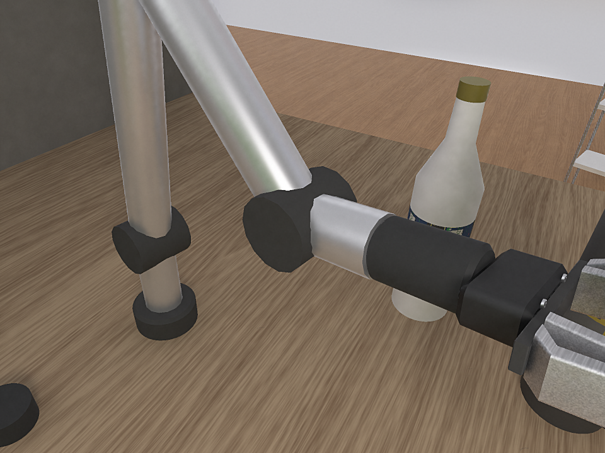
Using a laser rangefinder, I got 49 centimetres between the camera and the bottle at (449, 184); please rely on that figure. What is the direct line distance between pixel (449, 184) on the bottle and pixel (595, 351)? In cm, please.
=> 32 centimetres.
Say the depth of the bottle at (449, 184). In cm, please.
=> 49 centimetres.
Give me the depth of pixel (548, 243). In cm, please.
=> 76 centimetres.
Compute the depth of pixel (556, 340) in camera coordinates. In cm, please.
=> 19 centimetres.
